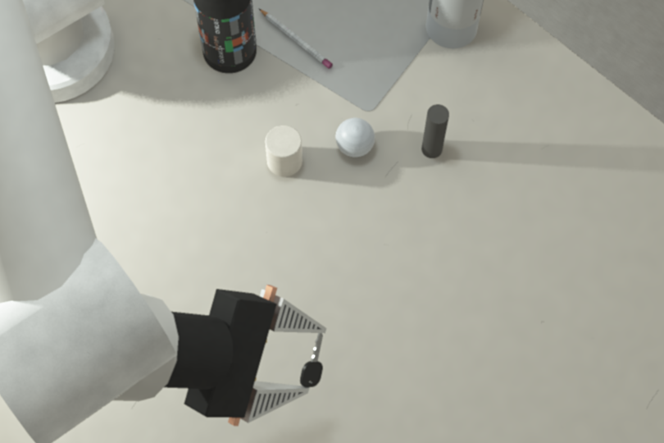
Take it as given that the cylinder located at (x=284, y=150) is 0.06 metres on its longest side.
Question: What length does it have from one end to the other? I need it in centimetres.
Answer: 6 cm

